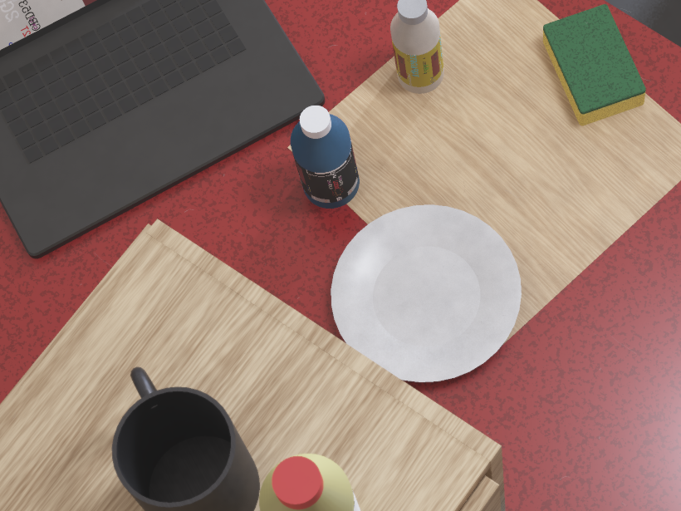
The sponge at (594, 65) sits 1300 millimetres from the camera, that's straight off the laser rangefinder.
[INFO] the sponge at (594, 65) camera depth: 1300 millimetres.
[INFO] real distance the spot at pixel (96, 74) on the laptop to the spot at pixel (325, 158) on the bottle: 234 millimetres.
